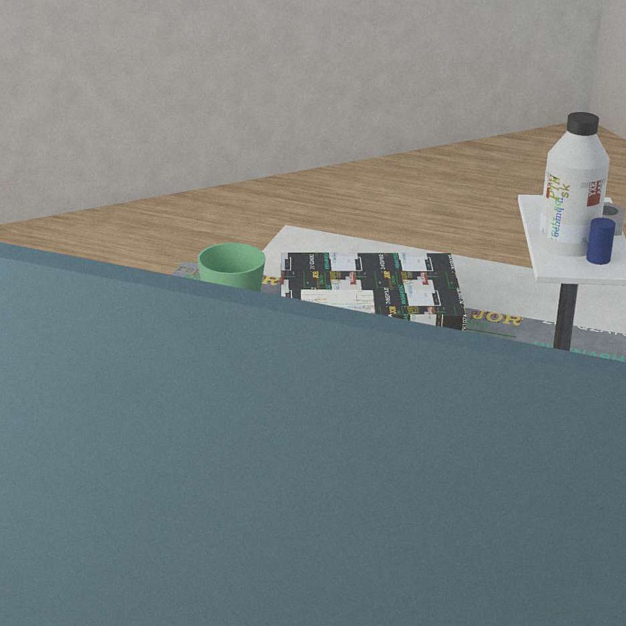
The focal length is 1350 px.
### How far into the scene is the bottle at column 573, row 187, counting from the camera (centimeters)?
The bottle at column 573, row 187 sits about 130.4 centimetres away.

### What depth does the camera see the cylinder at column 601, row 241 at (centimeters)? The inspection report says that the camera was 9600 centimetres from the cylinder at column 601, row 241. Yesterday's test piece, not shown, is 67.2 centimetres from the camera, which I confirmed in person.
That 9600 centimetres doesn't fit this picture. I'd estimate 131.3 centimetres.

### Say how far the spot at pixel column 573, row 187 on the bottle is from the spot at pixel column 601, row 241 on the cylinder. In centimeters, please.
Somewhere around 6 centimetres.

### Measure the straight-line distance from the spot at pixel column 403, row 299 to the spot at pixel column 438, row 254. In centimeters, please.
It's about 13.2 centimetres.

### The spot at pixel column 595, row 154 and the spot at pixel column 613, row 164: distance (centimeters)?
Roughly 322.9 centimetres.

